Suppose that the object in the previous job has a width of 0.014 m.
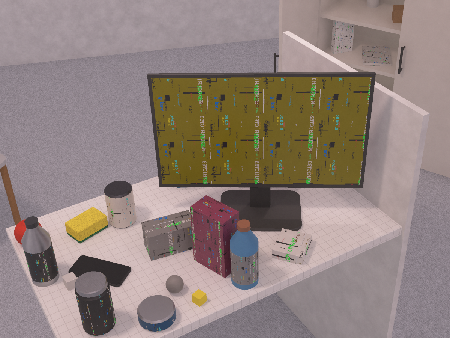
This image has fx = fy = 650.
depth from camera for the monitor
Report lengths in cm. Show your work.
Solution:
True size ≈ 53.8 cm
Opposite edges: (155, 152), (367, 151)
Size in the image = √((367 − 155)² + (152 − 151)²) = 212 px
Distance from the camera = focal length × true size / size in the image = 650 × 53.8 / 212 = 165.0 cm
